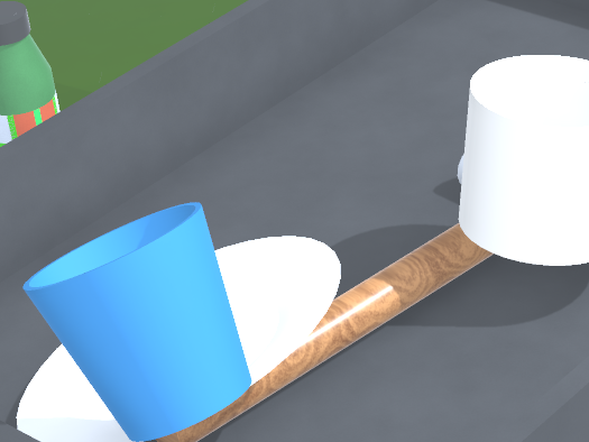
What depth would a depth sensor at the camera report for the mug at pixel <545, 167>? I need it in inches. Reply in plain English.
It's 41.7 in away.

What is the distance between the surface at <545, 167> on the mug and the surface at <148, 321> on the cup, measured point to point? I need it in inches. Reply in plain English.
approx 9.4 in

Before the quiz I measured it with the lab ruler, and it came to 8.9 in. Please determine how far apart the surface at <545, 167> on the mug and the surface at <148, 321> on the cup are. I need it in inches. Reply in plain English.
I'll go with the given 8.9 in.

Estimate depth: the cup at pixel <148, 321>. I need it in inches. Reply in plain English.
That's 35.1 in.

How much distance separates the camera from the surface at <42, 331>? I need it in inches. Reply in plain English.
That's 43.1 in.

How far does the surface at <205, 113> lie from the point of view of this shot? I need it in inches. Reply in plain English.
That's 48.1 in.

